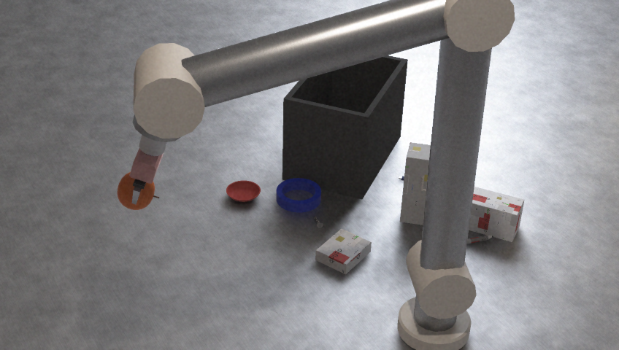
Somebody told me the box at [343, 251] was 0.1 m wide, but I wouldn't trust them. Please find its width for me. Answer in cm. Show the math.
Distance ≈ 206.3 cm
Opposite edges: (325, 242), (362, 259)
Size in pixels = √((362 − 325)² + (259 − 242)²) = 41 px
Focal length ≈ 980 px
Real size = distance × size in pixels / focal length = 206.3 × 41 / 980 = 8.6 cm
